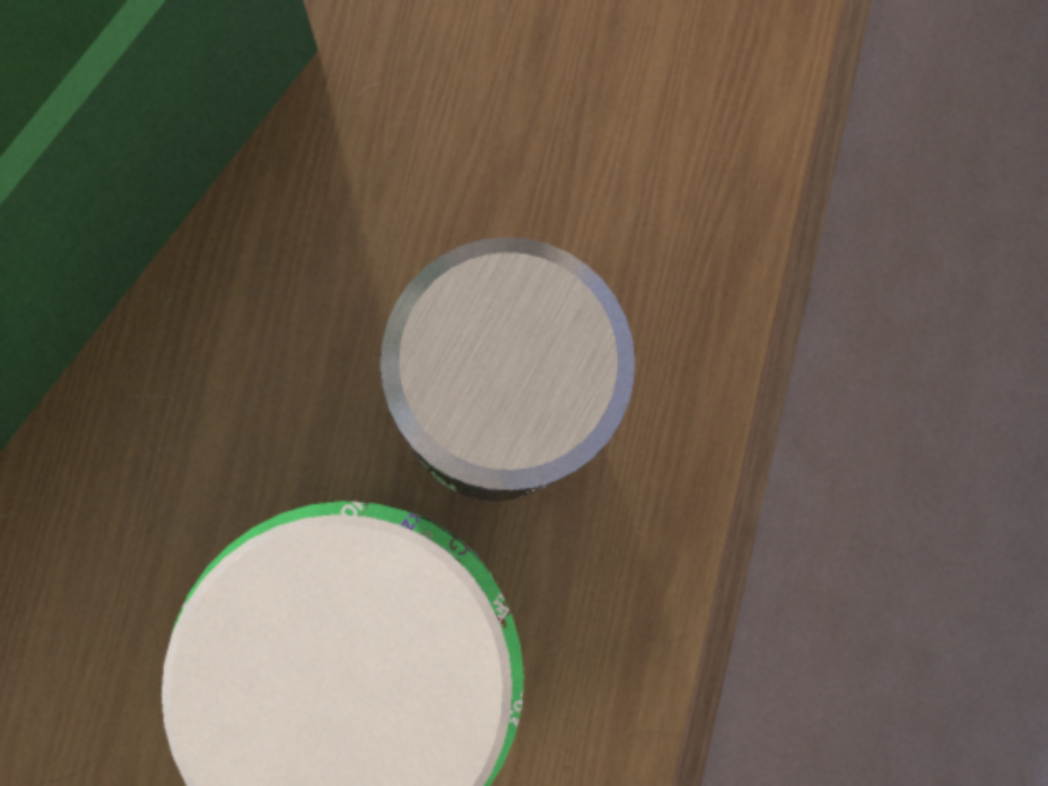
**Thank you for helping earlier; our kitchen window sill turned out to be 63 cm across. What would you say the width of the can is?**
5.2 cm

